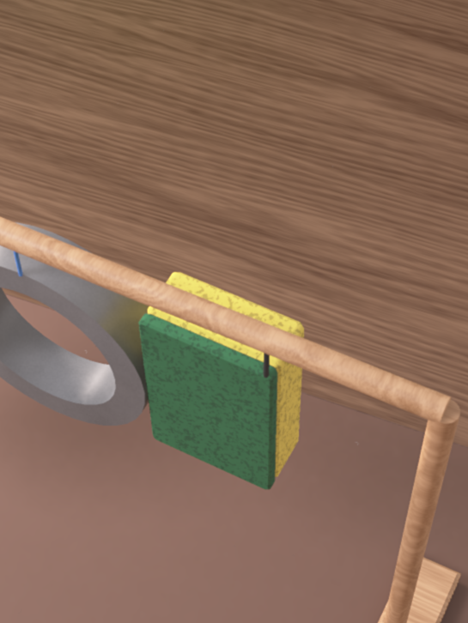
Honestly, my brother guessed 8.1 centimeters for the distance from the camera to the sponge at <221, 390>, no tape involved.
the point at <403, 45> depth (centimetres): 214.6
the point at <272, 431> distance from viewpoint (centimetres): 54
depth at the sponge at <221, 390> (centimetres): 53.2
